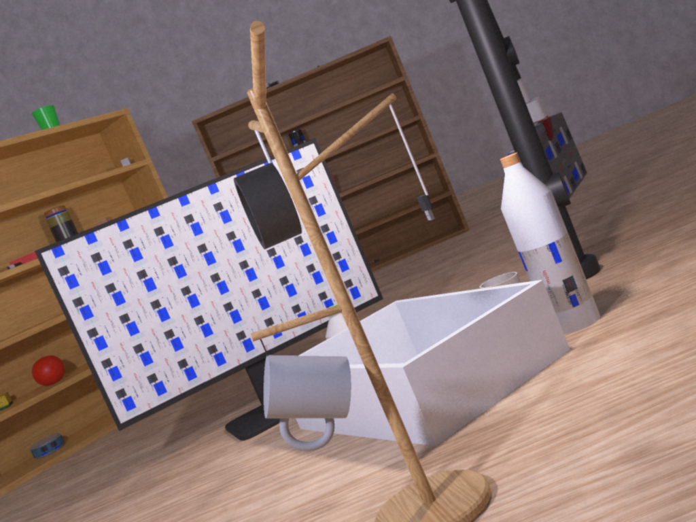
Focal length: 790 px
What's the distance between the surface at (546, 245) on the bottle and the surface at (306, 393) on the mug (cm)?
61.9 cm

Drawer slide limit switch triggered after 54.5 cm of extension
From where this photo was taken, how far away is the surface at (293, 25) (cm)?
469.5 cm

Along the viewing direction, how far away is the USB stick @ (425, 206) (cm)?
88.4 cm

